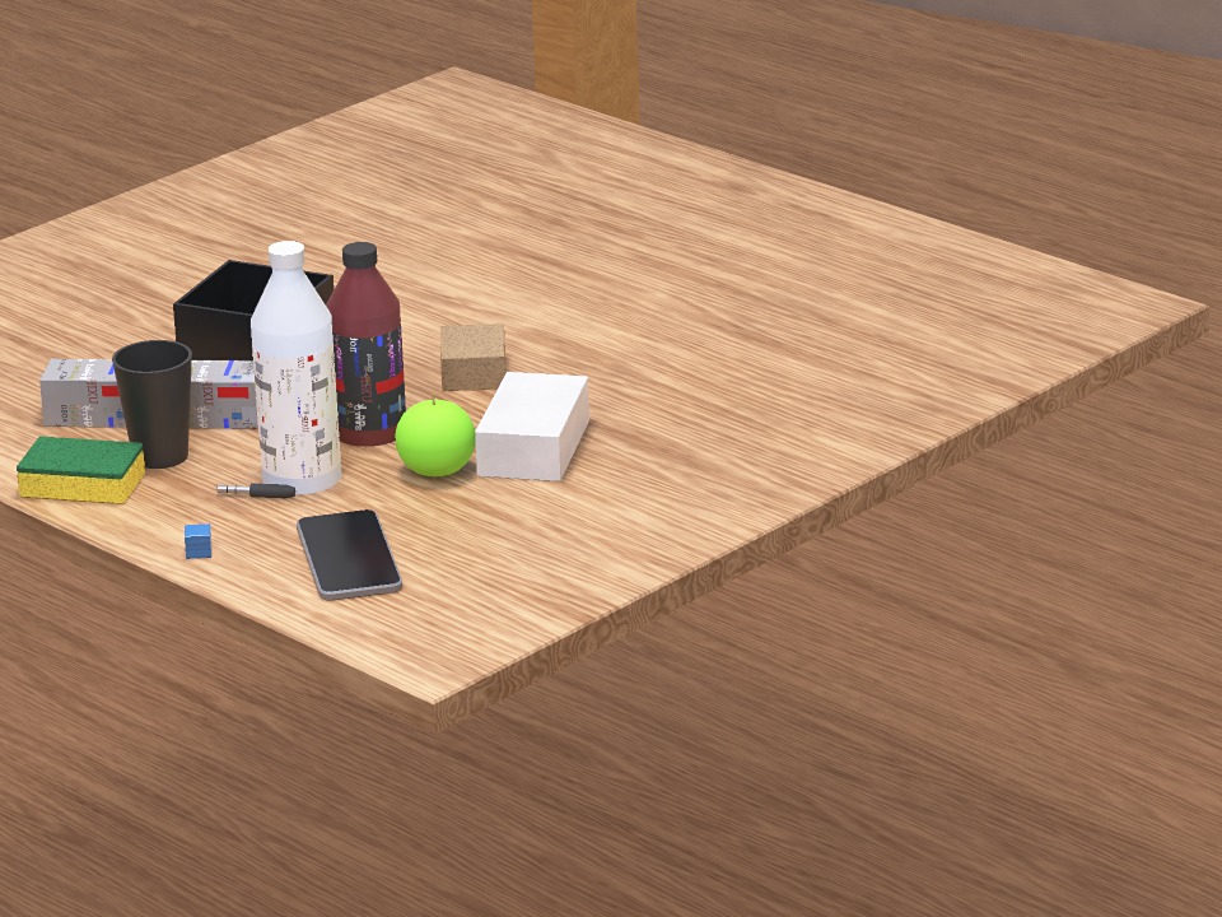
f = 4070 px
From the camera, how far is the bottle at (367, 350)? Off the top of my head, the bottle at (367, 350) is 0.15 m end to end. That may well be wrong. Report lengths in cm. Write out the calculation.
True size ≈ 18.3 cm
Endpoints: (356, 242), (376, 445)
Size in pixels = √((376 − 356)² + (445 − 242)²) = 204 px
Depth = focal length × true size / size in pixels = 4070 × 18.3 / 204 = 365.1 cm
